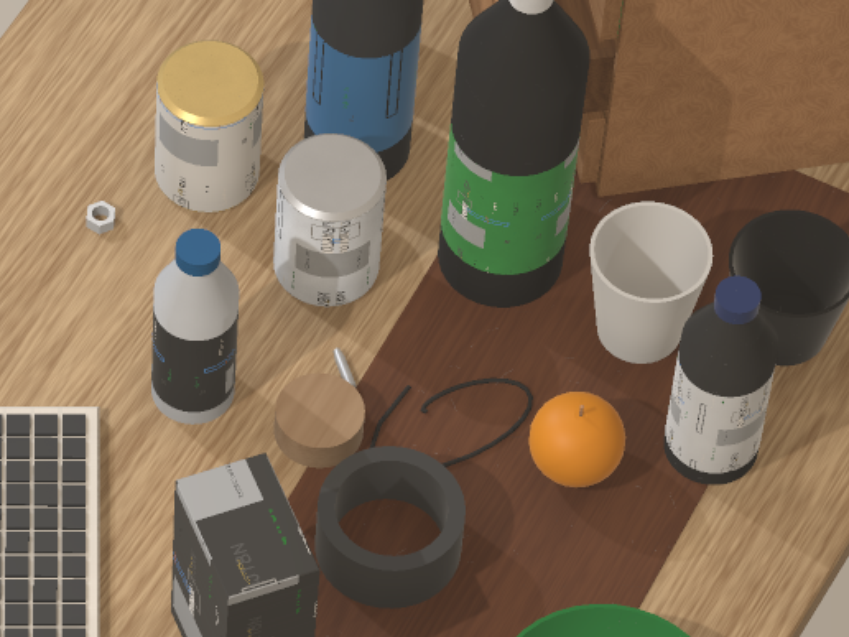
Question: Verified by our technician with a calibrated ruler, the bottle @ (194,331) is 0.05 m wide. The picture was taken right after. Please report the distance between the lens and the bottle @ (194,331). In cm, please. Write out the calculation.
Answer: True size ~ 5.0 cm (from the question)
Edges: (154, 325), (236, 327)
Size in the image = sqrt((236 - 154)**2 + (327 - 325)**2) = 82 px
Focal length ~ 5610 px
Depth = focal length * true size / size in the image = 5610 * 5.0 / 82 = 342.1 cm
